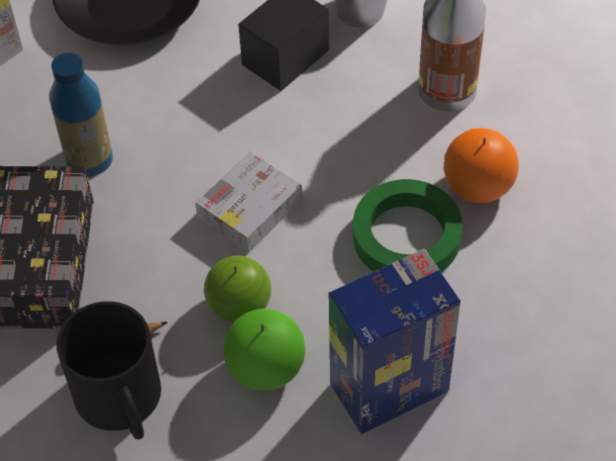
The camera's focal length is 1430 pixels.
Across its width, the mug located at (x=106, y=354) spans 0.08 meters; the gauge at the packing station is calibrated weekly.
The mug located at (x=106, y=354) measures 0.08 meters across.
